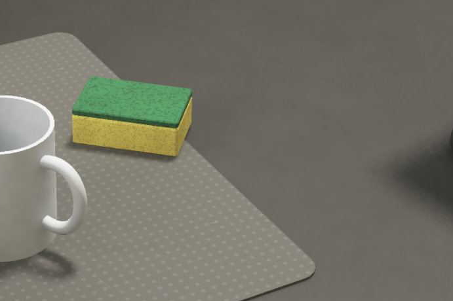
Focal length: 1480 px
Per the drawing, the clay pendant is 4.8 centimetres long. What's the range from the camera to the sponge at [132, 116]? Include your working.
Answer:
Actual size: about 10.2 cm
Endpoints: (72, 108), (190, 123)
Size in the image = sqrt((190 - 72)^2 + (123 - 108)^2) = 119 px
Depth = focal length * actual size / size in the image = 1480 * 10.2 / 119 = 126.9 cm
